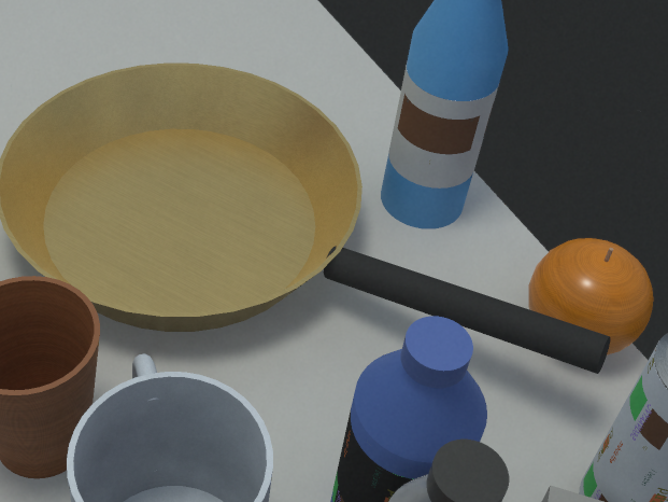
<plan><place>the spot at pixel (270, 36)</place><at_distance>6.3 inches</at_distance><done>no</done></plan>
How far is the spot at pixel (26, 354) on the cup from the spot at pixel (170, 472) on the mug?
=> 4.1 inches
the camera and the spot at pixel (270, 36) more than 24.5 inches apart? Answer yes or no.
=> yes
